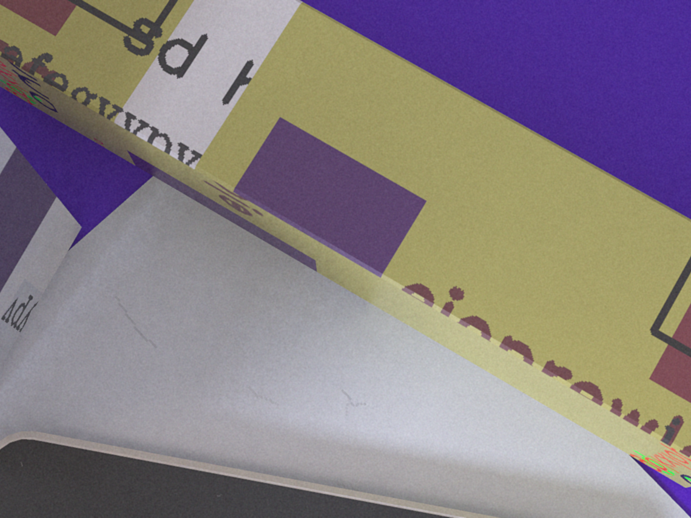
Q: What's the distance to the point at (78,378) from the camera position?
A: about 32.4 centimeters
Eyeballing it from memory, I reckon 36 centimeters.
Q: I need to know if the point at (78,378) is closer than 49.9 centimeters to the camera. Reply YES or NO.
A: YES
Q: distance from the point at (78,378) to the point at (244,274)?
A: about 4.6 centimeters
